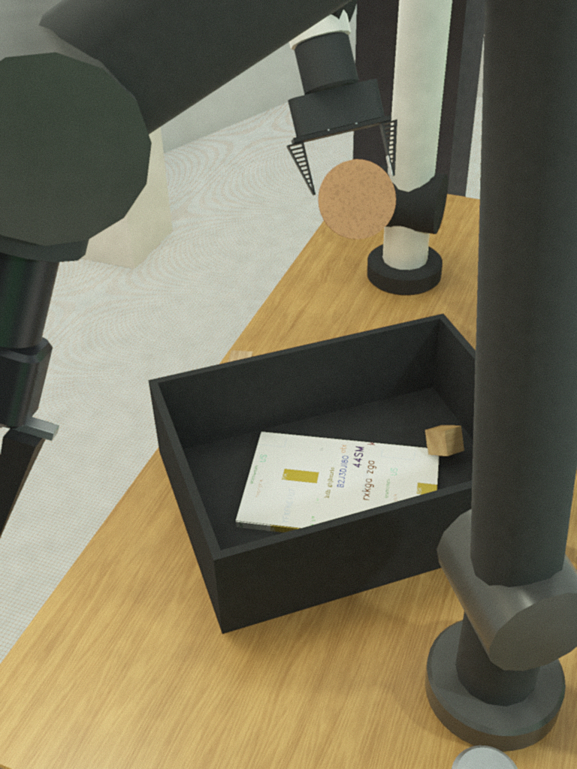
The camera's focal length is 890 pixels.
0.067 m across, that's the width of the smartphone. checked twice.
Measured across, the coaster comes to 0.093 m.
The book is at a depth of 1.098 m.
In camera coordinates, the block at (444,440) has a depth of 1.099 m.
